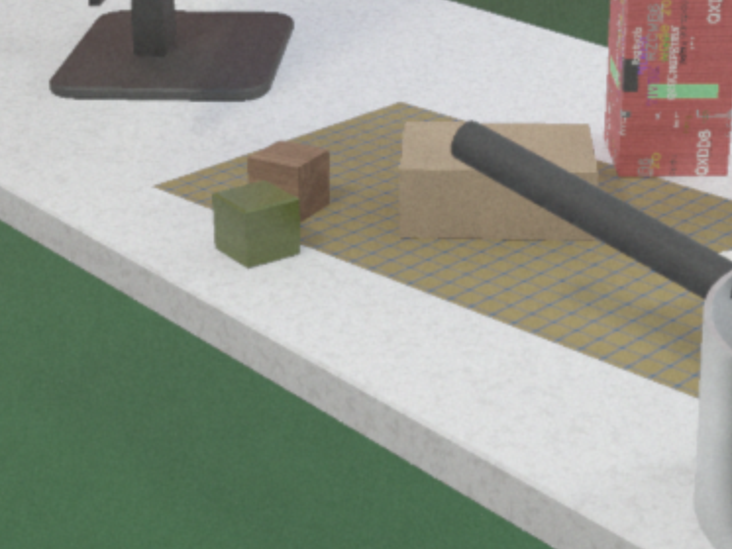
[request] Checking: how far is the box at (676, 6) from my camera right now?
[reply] That's 109.1 cm.
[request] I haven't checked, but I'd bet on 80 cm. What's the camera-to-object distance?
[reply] Roughly 109.1 cm.
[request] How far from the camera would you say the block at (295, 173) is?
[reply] The depth is 105.7 cm.
